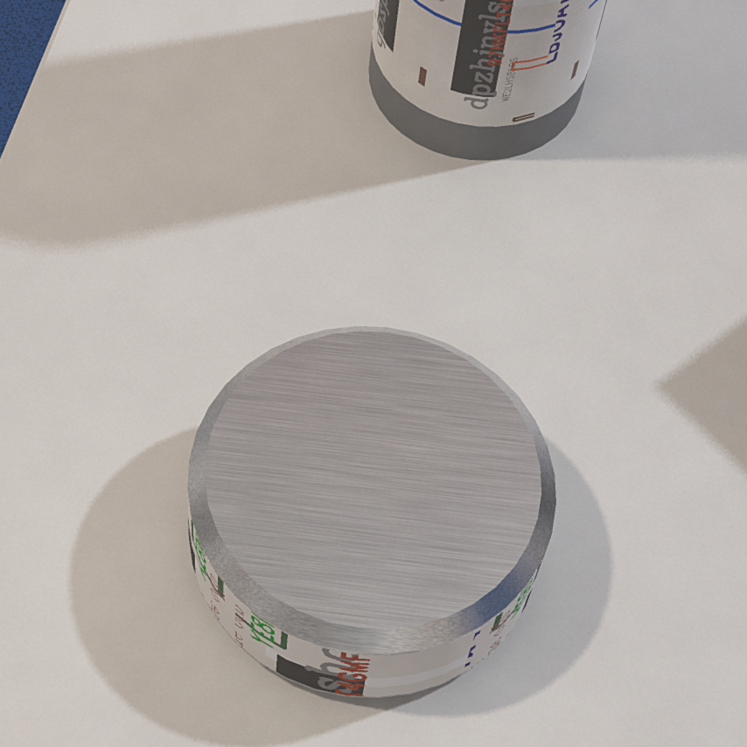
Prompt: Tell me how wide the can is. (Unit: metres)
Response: It's about 0.083m across.

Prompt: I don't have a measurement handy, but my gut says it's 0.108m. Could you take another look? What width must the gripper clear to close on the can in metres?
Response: I'd estimate 0.083m.

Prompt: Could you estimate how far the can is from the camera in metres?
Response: Its depth is about 0.399m.

